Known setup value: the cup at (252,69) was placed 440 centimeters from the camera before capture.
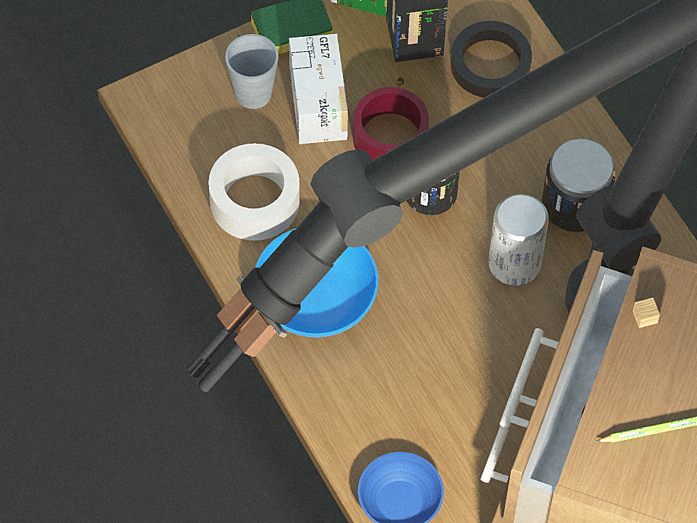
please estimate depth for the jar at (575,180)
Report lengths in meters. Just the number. 4.18
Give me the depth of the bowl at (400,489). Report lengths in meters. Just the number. 4.05
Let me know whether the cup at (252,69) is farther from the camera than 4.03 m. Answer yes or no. Yes.
